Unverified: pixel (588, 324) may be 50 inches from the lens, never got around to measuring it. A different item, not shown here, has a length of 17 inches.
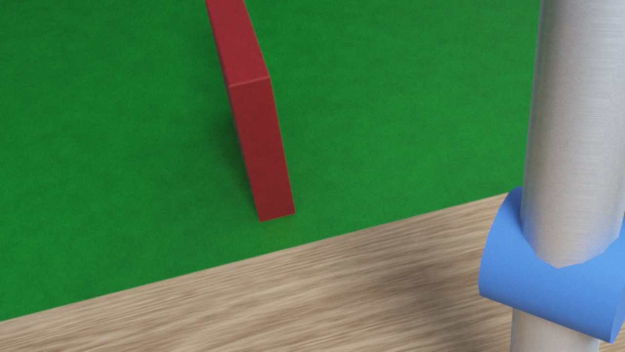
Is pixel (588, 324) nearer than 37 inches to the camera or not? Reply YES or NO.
YES
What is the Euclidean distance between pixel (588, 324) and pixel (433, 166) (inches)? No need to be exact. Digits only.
68
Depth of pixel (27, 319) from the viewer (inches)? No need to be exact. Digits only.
26
